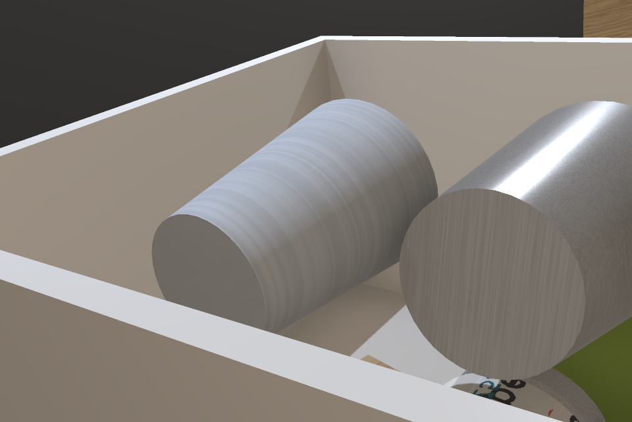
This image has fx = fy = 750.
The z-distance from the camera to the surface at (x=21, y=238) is 31 centimetres.
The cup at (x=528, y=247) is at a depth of 22 centimetres.
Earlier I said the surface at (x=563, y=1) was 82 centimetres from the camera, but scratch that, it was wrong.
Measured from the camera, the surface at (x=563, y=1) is 84 centimetres away.
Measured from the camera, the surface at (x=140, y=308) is 17 centimetres away.
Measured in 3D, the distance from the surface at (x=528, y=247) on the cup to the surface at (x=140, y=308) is 11 centimetres.
